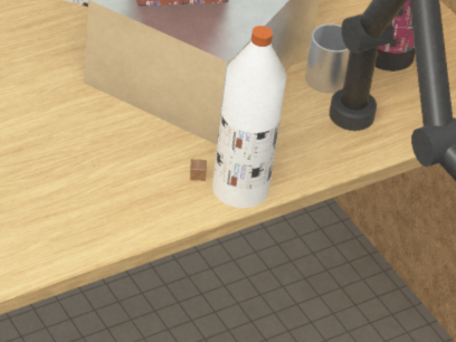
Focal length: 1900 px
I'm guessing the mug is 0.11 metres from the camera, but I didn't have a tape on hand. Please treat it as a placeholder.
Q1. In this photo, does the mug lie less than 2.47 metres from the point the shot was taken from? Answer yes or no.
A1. no

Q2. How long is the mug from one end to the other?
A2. roughly 0.11 metres

